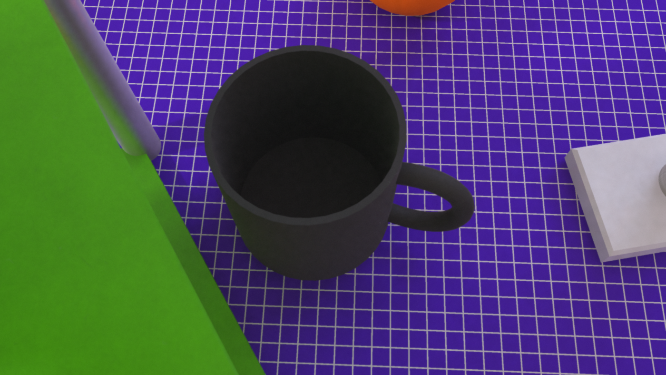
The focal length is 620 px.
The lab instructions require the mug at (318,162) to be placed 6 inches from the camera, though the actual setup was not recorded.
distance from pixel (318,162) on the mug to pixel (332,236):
3.6 inches
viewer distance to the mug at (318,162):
13.5 inches
